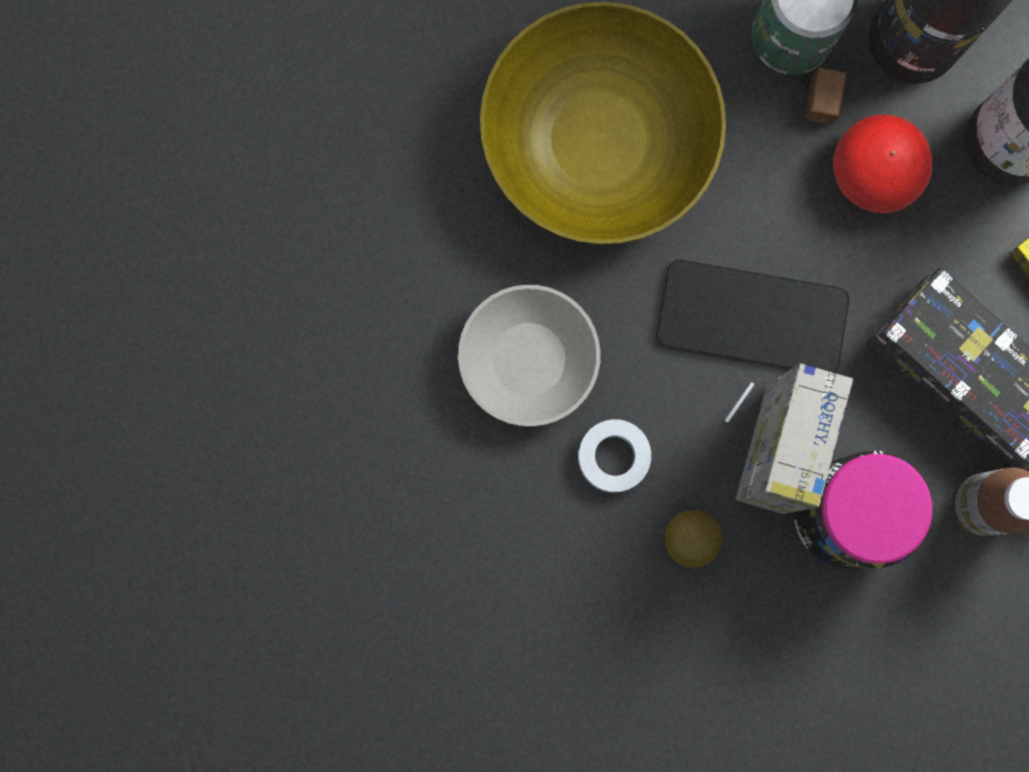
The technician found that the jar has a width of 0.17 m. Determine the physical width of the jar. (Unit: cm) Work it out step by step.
Actual size = 17.0 cm, as given
So the width is 17.0 cm.
